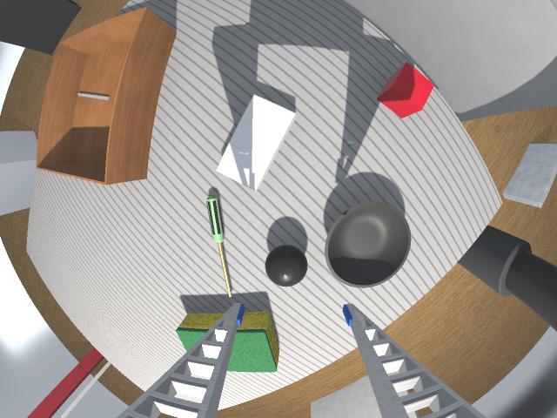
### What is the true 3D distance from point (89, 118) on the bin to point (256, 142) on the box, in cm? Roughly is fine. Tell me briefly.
I'd say 25 cm.

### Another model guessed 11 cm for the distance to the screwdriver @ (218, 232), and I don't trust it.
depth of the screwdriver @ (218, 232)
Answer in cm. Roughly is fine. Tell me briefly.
I'd estimate 21 cm.

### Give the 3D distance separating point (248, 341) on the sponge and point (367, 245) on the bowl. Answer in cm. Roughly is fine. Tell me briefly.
It's about 16 cm.

